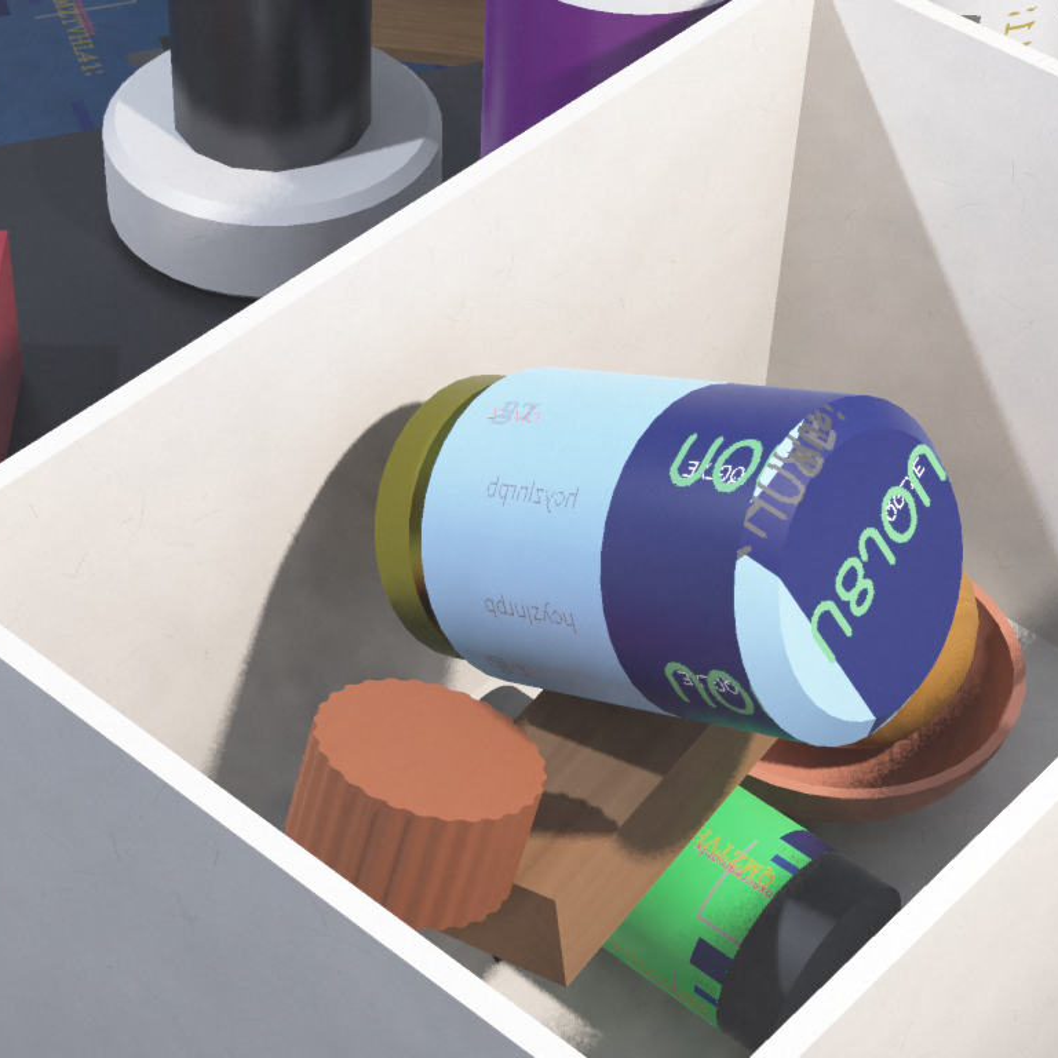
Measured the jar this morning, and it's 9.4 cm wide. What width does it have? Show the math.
Actual size = 9.4 cm (given)
So the width is 9.4 cm.
